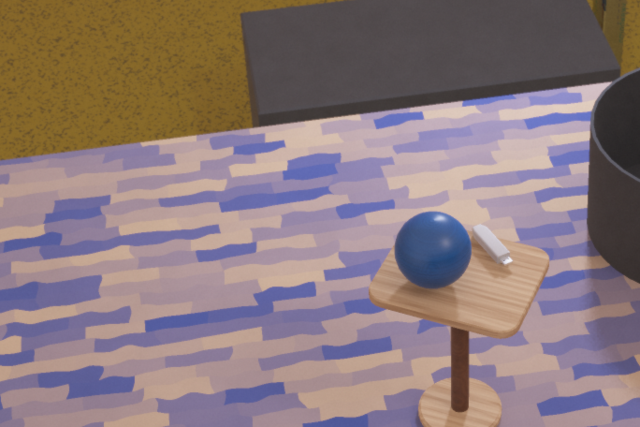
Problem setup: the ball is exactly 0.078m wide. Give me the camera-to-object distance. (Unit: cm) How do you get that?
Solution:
Real size ≈ 7.8 cm (your figure)
Opposite edges: (398, 232), (467, 267)
Apparent size = √((467 − 398)² + (267 − 232)²) = 77 px
Focal length ≈ 1530 px
Depth = focal length × real size ÷ apparent size = 1530 × 7.8 ÷ 77 = 155.0 cm
